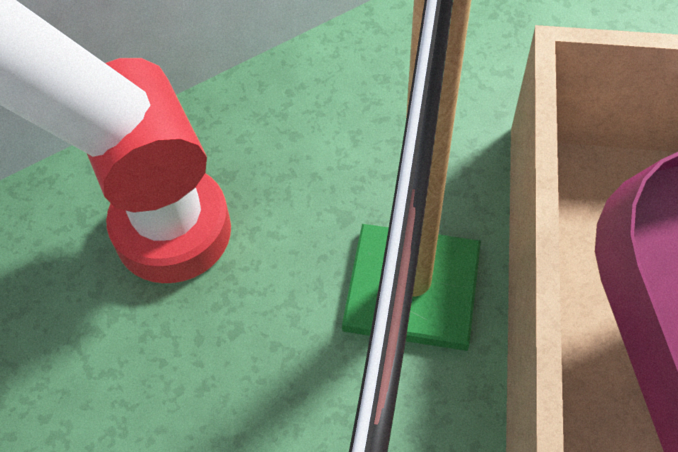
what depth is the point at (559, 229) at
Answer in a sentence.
The distance between the lens and the point at (559, 229) is 66 cm.

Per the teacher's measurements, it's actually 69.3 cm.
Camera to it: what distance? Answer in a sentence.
The depth of the point at (559, 229) is 69.3 cm.

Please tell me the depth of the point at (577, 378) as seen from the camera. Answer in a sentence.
The camera sees the point at (577, 378) at a depth of 62.5 cm.

